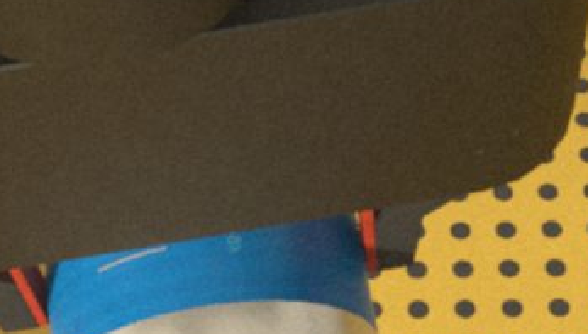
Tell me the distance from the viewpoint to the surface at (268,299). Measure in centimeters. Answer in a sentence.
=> The range from the camera to the surface at (268,299) is 31.5 centimeters.
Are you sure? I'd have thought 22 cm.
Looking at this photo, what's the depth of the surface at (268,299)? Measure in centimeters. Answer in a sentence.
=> Measured from the camera, the surface at (268,299) is 31.5 centimeters away.
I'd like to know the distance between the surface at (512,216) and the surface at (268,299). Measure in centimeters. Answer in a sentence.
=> The 3D distance between the surface at (512,216) and the surface at (268,299) comes to 20.6 centimeters.
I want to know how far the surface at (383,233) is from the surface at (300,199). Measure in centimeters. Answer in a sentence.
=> The segment joining the surface at (383,233) and the surface at (300,199) has a length of 6.2 centimeters.
